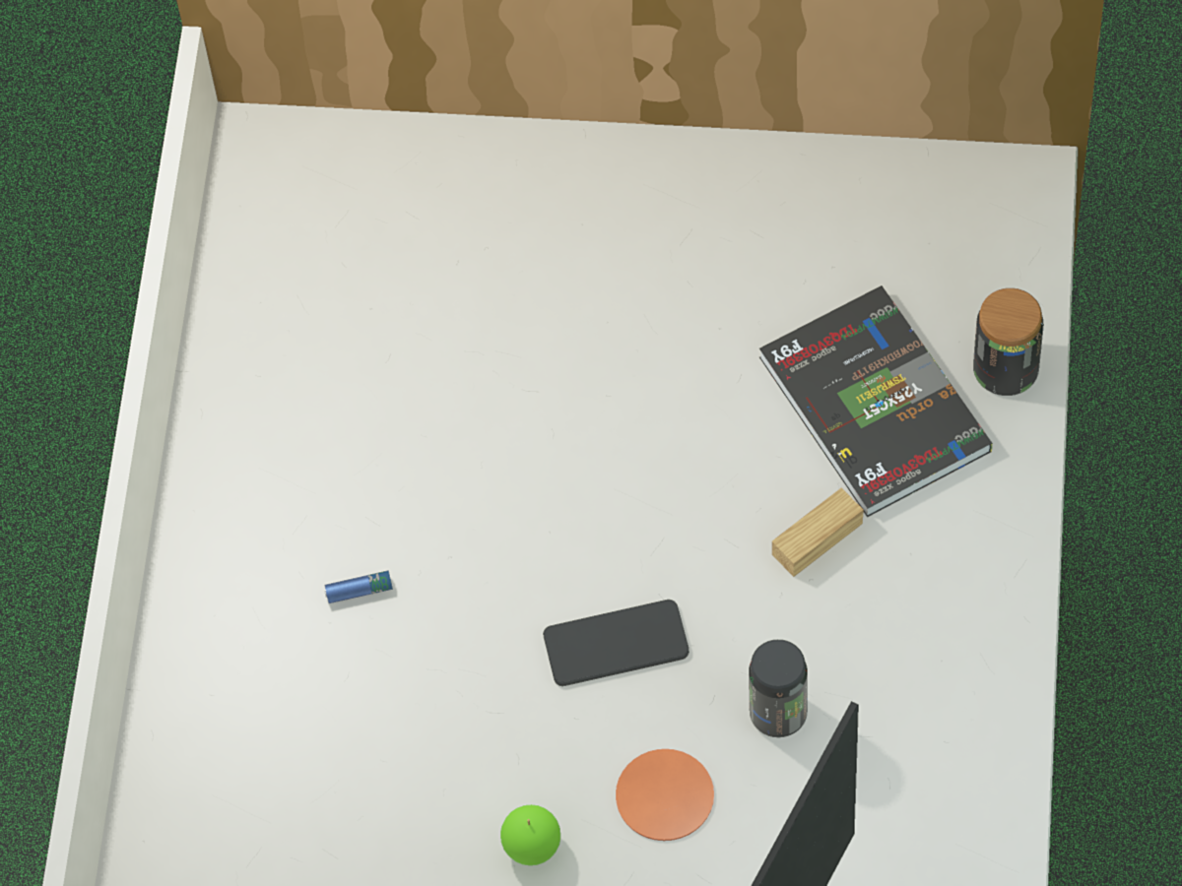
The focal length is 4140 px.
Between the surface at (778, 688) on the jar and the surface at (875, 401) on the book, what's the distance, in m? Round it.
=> ~0.4 m
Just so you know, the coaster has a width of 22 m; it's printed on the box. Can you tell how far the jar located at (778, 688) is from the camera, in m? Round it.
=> ~4.2 m
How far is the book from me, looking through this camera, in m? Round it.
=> ~4.4 m
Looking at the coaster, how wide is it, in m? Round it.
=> About 0.1 m, going by the photo. Is 22 m a typo?
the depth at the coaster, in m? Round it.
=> ~4.3 m
